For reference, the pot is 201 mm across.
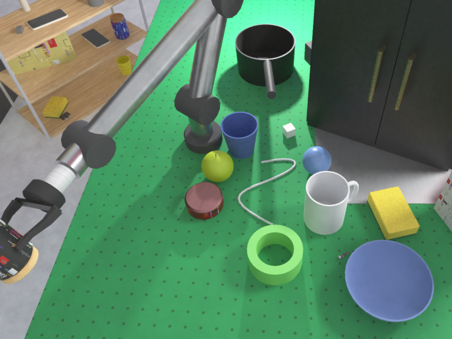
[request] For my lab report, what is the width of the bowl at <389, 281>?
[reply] 169 mm
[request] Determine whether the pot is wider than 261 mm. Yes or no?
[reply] no
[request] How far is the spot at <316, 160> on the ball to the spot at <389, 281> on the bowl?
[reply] 315 mm
